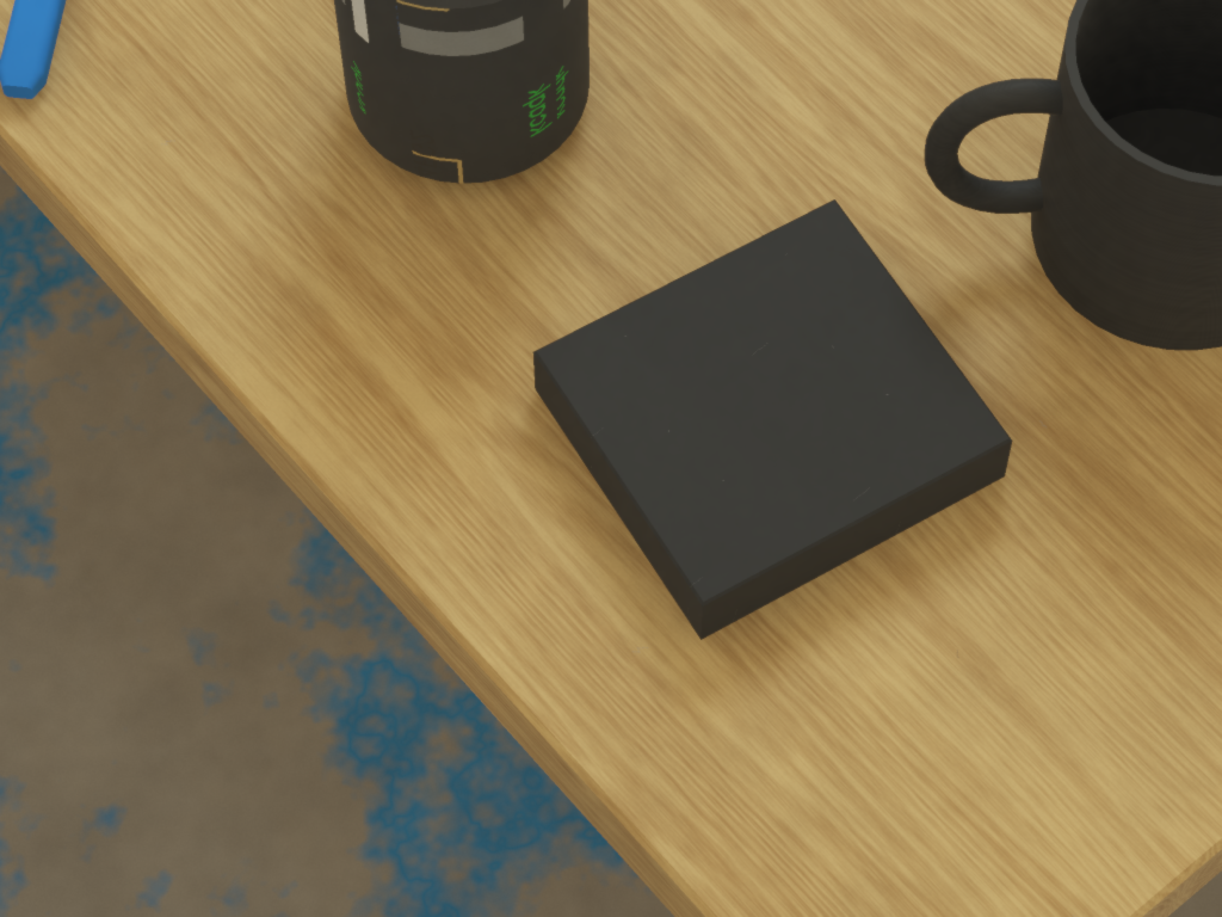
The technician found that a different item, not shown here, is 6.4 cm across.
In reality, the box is 10.7 cm wide.
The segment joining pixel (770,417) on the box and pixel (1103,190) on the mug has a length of 11.4 cm.
